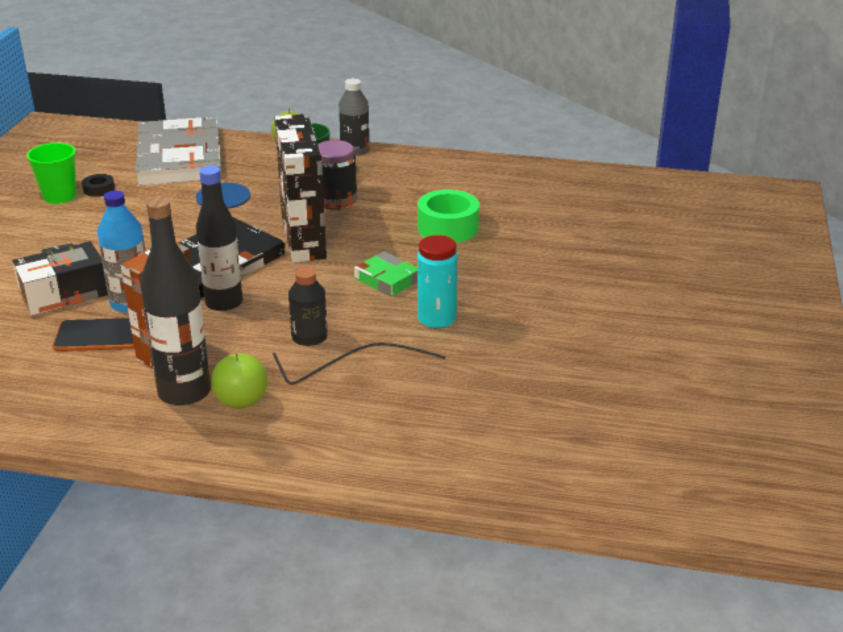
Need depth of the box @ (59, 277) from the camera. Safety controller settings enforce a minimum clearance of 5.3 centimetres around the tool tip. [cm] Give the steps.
Real span ≈ 9.1 cm
Opposite edges: (54, 250), (67, 304)
Span in the image = √((67 − 54)² + (304 − 250)²) = 56 px
Focal length ≈ 1160 px
Depth = focal length × real span / span in the image = 1160 × 9.1 / 56 = 188.5 cm
